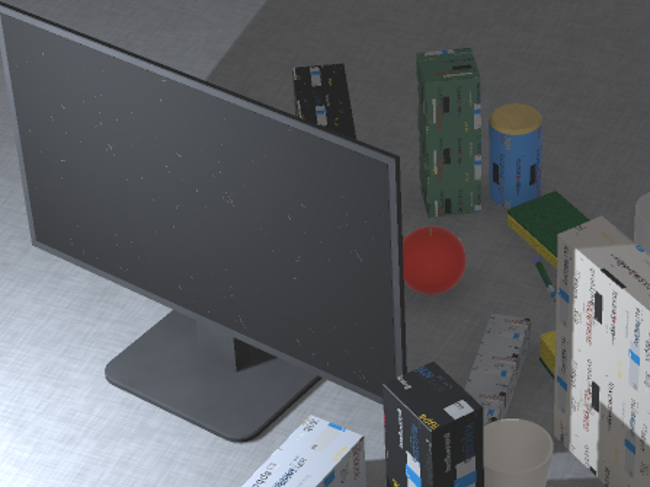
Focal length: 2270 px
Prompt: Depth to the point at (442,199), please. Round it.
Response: approximately 9 ft

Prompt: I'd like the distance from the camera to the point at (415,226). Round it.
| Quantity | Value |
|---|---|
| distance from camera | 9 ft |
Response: 9 ft

